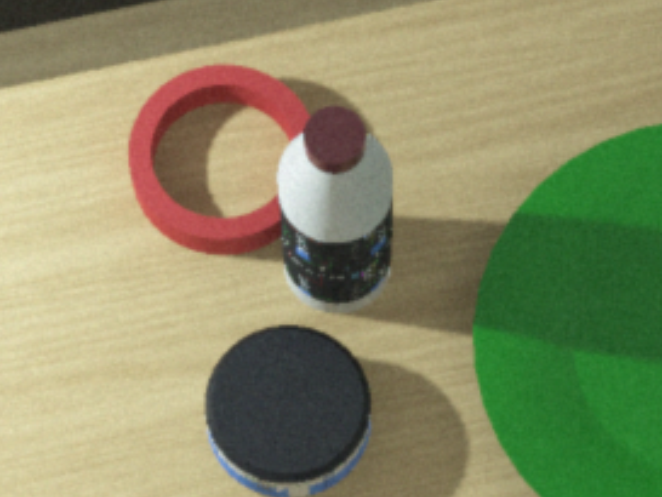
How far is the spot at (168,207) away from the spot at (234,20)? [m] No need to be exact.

0.8 metres

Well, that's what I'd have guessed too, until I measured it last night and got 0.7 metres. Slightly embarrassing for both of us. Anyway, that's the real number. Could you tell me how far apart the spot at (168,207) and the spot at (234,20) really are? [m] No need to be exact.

0.7 metres

